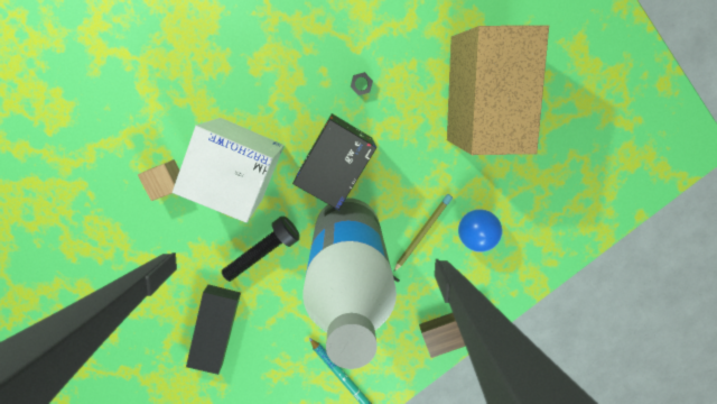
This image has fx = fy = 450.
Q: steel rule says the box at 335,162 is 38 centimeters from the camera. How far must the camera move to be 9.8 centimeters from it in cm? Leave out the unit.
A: 28.2
